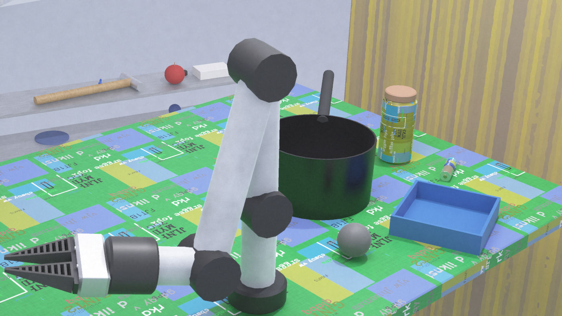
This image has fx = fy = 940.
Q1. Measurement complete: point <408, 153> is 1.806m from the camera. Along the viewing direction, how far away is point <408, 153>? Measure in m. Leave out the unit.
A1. 1.806

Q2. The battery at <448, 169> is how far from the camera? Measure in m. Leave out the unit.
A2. 1.754

